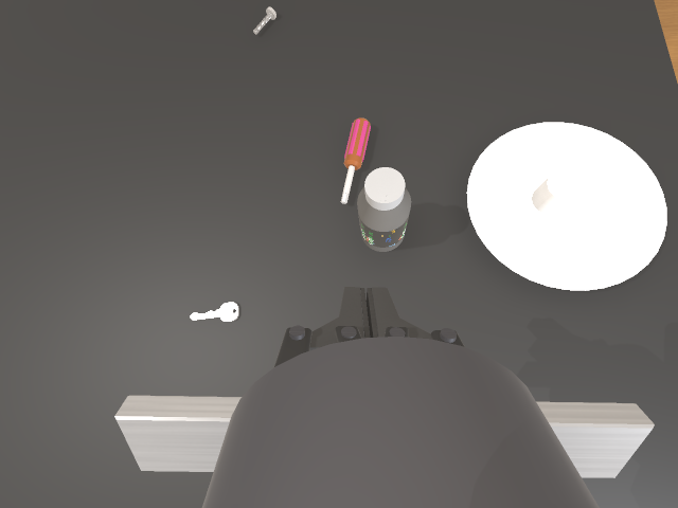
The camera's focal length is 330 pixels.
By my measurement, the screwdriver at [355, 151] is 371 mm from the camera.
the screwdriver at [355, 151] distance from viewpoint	371 mm.
